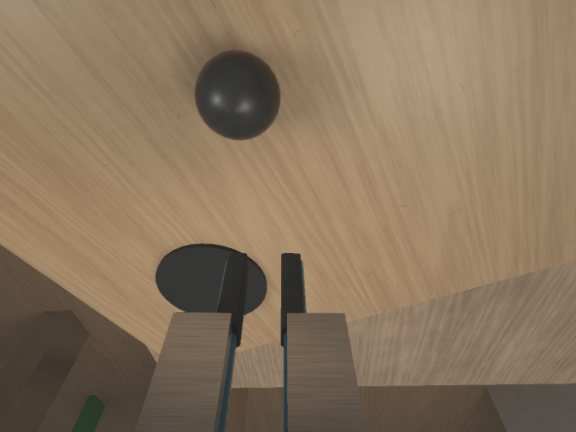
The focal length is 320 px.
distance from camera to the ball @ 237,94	0.139 m
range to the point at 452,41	0.162 m
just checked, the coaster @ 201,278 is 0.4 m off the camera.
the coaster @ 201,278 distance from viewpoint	0.4 m
